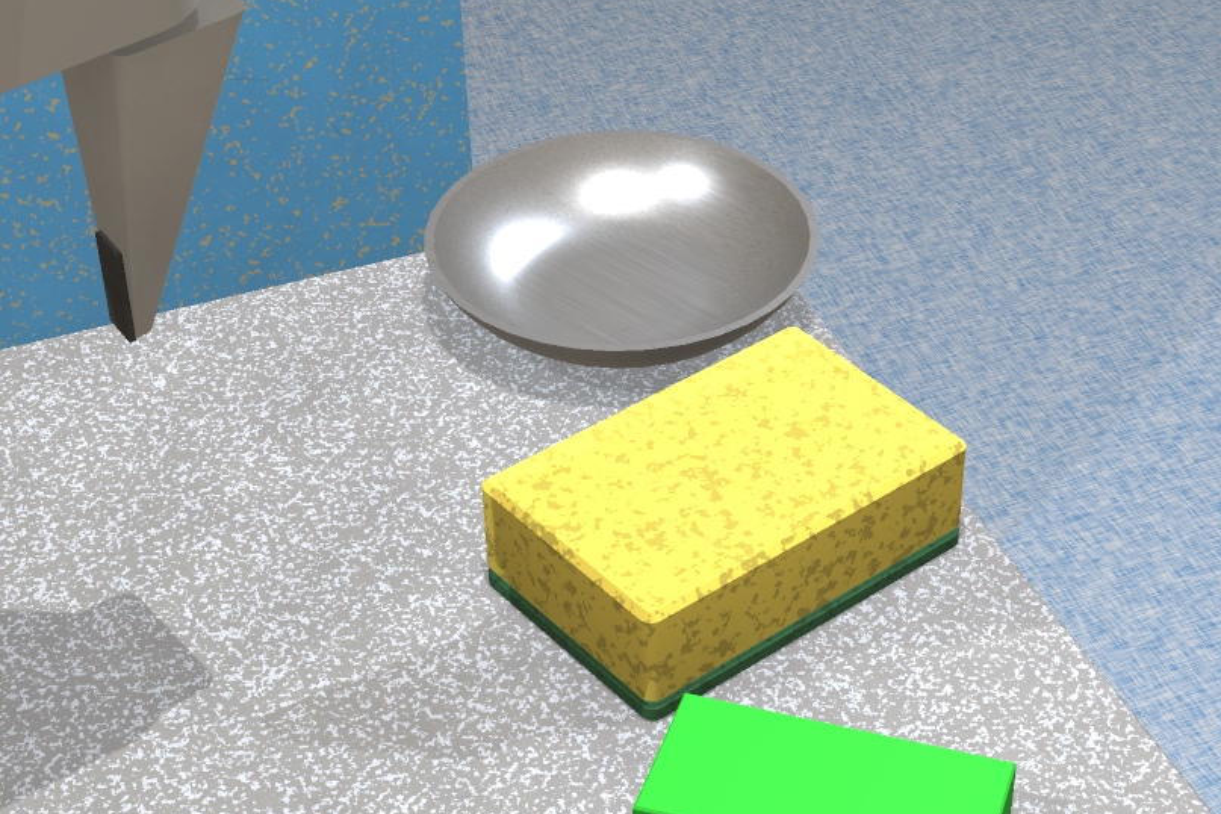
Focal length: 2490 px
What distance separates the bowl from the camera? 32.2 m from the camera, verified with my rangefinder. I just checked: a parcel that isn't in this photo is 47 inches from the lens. It looks closer to 32.2 inches, so I'd double-check that 32.2 m.
